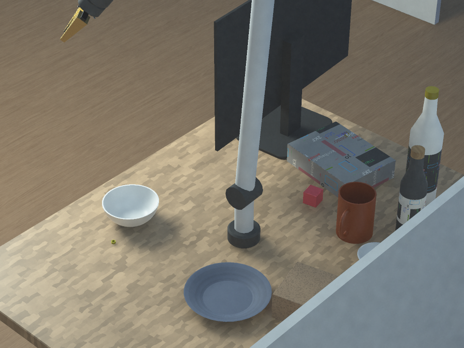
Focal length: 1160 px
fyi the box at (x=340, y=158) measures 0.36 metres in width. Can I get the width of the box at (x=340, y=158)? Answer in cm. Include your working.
Real size = 36.0 cm (from the question)
No estimate is needed, so the answer is 36.0 cm.
